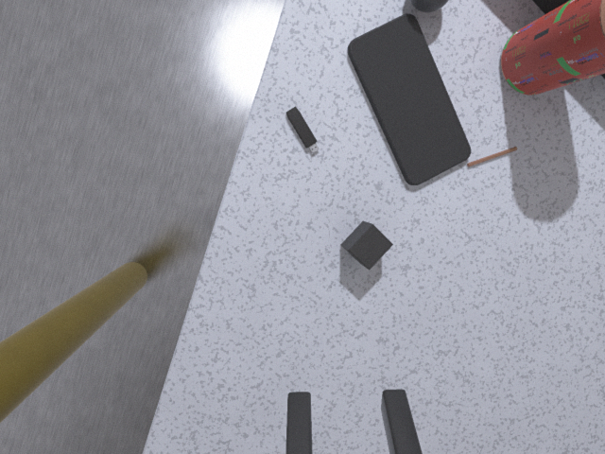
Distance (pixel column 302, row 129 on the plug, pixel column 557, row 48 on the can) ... 22 cm
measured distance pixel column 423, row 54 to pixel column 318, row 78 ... 10.3 cm
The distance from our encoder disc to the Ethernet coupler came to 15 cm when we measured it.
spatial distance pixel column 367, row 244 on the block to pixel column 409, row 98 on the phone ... 14.6 cm
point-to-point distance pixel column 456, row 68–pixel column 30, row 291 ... 128.9 cm
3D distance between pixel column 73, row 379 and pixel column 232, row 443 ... 106.7 cm
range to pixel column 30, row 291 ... 118.2 cm
